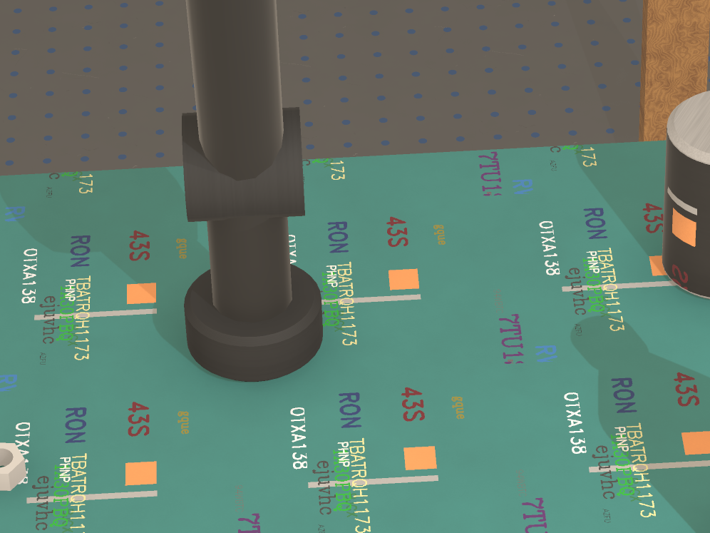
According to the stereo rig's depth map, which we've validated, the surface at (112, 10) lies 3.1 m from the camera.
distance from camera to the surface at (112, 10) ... 3.1 m.
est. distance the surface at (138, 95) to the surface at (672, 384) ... 1.39 m.
